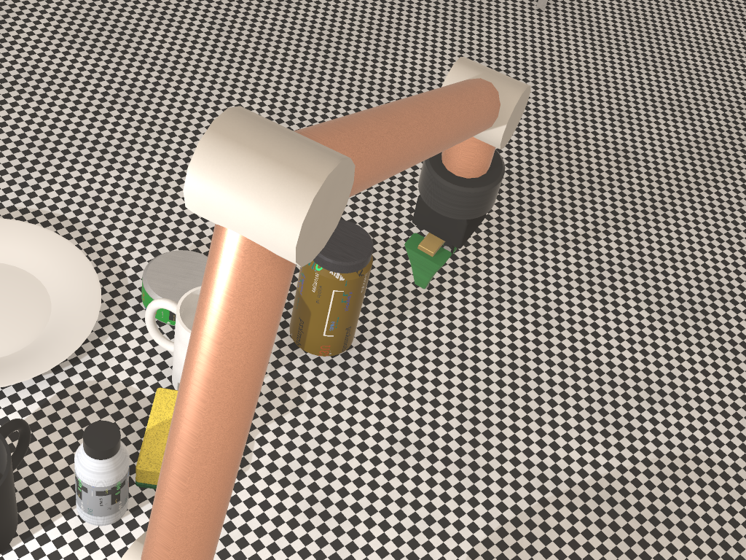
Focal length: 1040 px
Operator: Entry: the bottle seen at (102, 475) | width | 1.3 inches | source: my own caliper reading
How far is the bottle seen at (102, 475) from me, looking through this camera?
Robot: 26 inches
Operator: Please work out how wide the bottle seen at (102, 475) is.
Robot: 1.3 inches
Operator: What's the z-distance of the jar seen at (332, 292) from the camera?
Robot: 30.7 inches
